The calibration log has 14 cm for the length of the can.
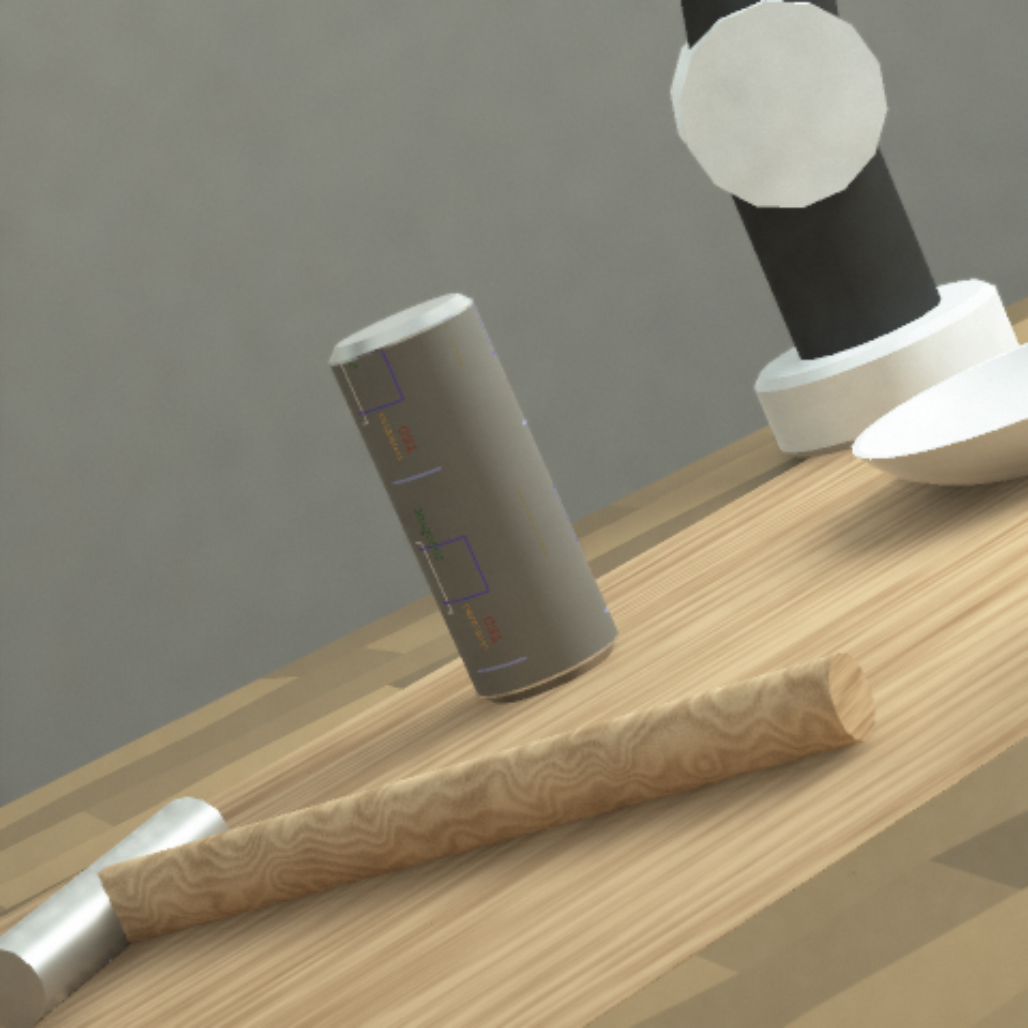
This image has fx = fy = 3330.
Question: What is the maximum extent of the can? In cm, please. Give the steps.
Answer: True size = 14.0 cm (as stated)
No estimate is needed, so the answer is 14.0 cm.
